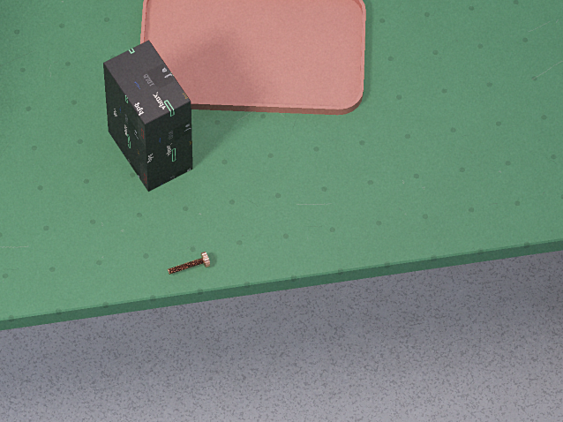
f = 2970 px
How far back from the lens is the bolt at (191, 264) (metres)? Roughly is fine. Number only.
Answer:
3.6
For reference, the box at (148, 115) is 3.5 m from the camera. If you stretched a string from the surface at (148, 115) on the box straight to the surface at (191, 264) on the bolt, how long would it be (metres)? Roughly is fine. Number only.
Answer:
0.2
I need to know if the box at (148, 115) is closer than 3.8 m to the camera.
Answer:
Yes.
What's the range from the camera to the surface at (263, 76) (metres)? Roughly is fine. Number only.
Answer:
3.7
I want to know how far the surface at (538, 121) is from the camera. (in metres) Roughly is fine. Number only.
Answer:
3.7
